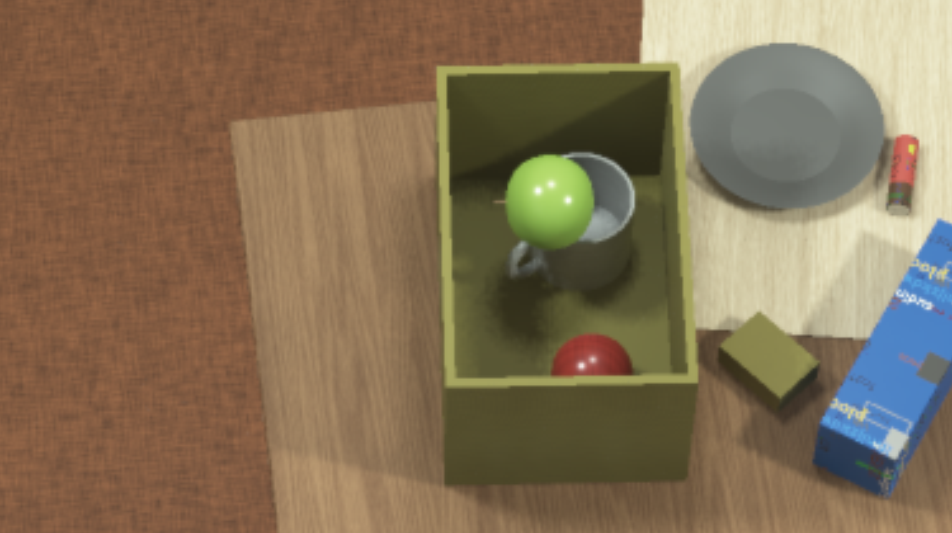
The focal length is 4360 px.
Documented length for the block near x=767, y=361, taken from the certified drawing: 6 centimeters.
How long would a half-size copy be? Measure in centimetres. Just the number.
3

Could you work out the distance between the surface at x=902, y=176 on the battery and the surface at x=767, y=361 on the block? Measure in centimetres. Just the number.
17

